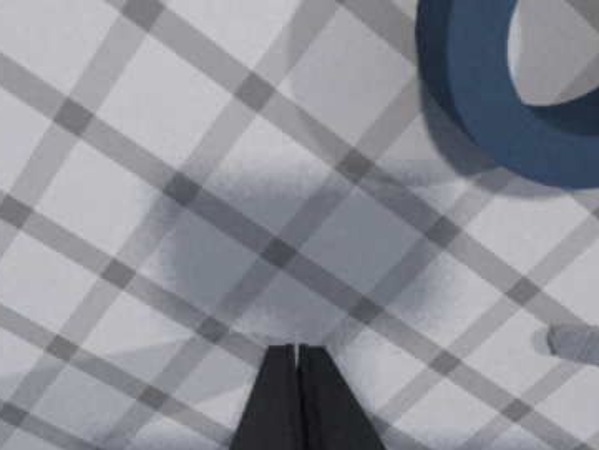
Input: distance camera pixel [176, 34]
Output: 100 mm.
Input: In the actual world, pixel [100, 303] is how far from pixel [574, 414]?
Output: 114 mm.
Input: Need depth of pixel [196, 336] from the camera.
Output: 129 mm.
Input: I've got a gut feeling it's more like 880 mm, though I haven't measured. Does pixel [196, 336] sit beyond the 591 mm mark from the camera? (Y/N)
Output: N.
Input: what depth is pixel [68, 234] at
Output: 116 mm.
